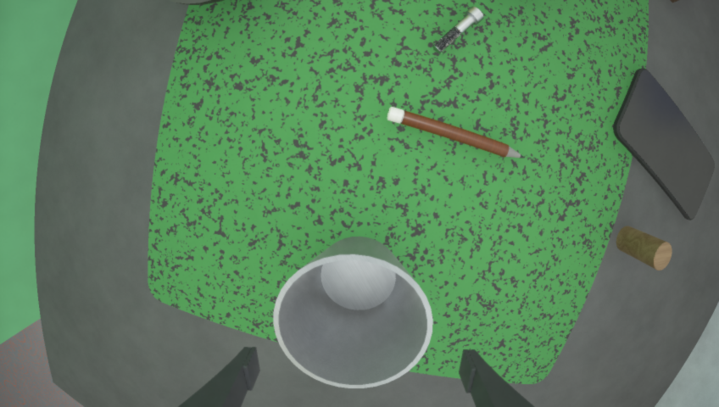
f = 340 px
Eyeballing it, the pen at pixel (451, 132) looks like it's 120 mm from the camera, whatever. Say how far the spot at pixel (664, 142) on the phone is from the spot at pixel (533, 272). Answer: ~175 mm.
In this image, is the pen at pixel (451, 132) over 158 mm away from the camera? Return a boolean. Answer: True
